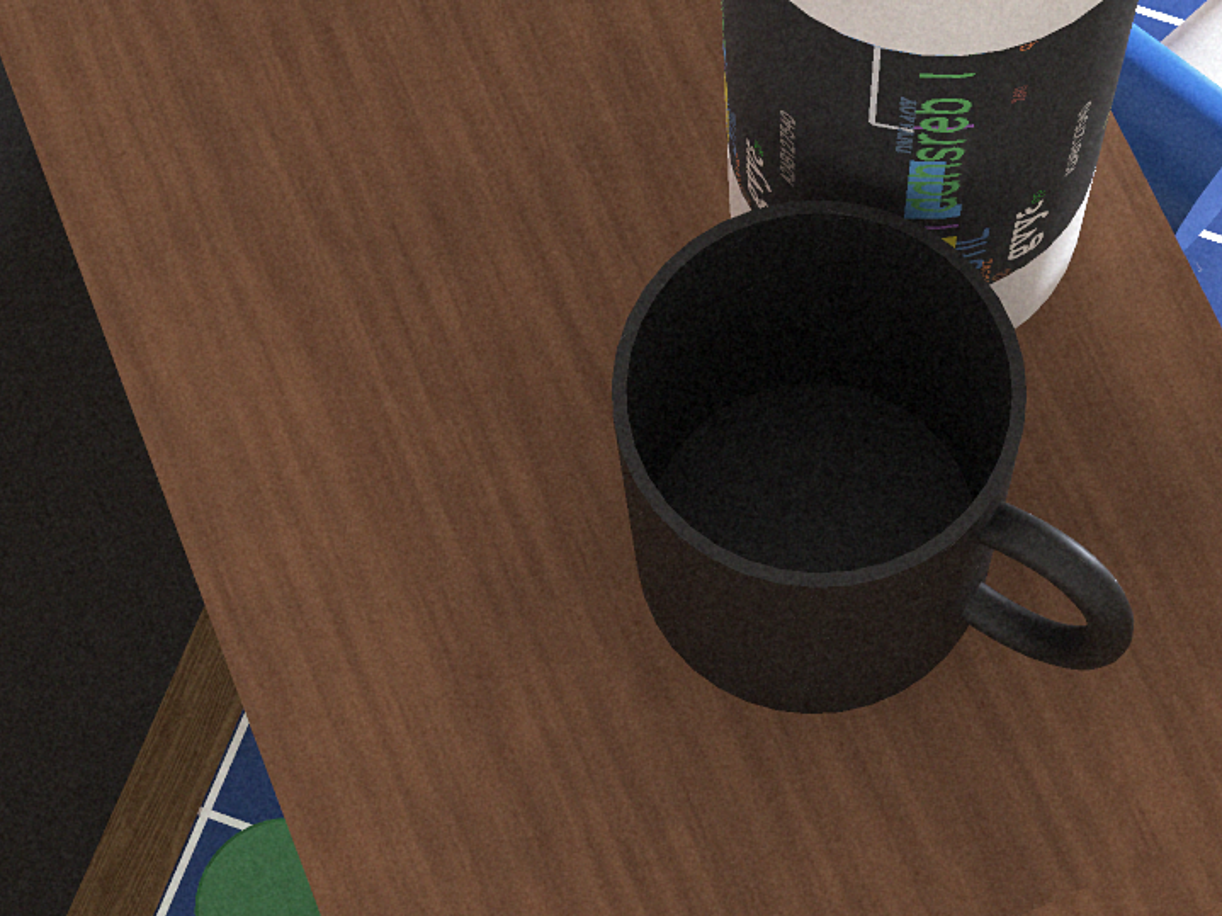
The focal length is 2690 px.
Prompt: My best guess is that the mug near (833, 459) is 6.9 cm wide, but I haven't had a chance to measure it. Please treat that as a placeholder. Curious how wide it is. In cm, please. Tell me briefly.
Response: 8.3 cm wide.

